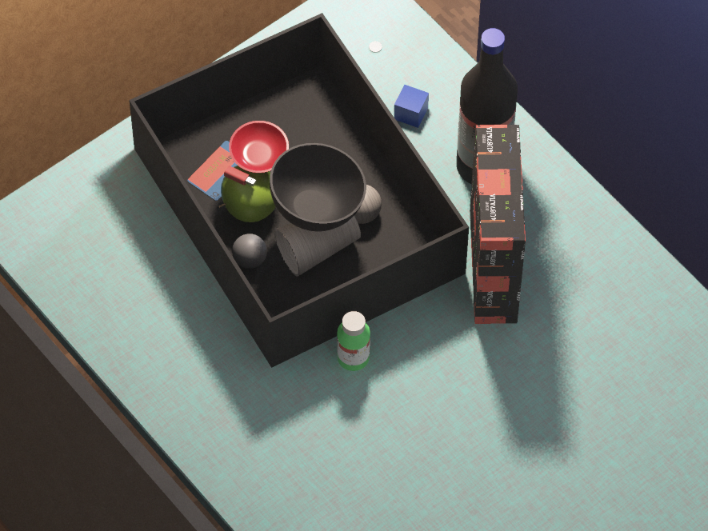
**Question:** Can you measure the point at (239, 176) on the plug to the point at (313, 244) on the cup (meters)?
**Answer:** 0.14 m.

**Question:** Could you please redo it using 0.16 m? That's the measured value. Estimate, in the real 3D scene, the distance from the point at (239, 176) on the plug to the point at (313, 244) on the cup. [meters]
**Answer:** 0.16 m.

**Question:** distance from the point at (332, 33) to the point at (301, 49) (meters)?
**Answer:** 0.08 m.

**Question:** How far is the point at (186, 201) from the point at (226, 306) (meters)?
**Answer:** 0.18 m.

